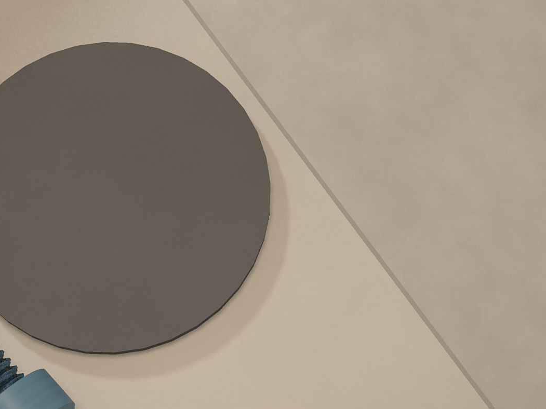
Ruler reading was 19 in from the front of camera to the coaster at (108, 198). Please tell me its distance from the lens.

19 in

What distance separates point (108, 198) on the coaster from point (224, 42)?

27.3 in

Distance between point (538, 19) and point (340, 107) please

6.8 in

